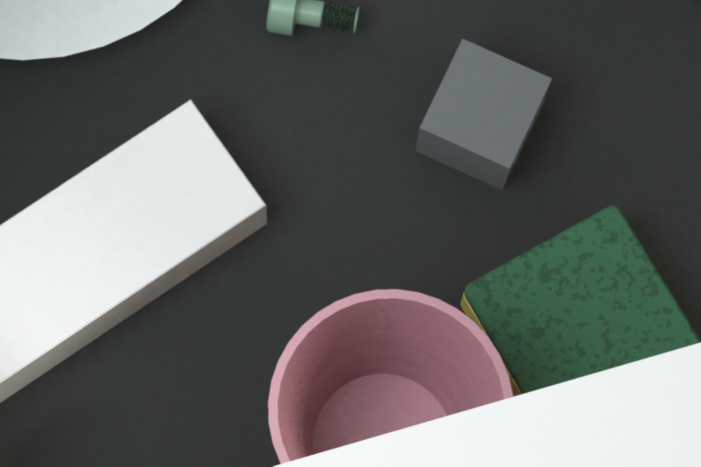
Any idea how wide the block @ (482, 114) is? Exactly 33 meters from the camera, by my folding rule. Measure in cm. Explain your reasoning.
33 meters can't be right, so I'll go by the picture.
Distance from the camera ≈ 79.5 cm
Opposite edges: (436, 93), (527, 134)
Apparent size = √((527 − 436)² + (134 − 93)²) = 100 px
Focal length ≈ 2260 px
Physical size = distance from the camera × apparent size / focal length = 79.5 × 100 / 2260 = 3.5 cm
